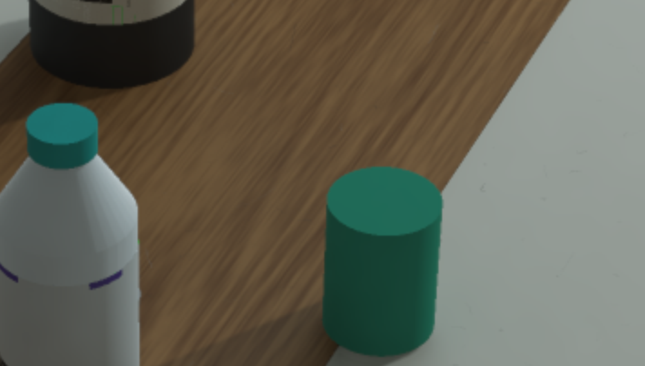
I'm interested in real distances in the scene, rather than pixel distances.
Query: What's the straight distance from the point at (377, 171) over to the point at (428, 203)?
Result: ~33 mm
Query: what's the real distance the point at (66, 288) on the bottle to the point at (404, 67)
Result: 357 mm
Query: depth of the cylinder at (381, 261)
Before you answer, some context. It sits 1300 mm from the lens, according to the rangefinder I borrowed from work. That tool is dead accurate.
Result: No need to estimate: it's 1300 mm.
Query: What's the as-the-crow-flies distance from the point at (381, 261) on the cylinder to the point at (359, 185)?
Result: I get 42 mm.
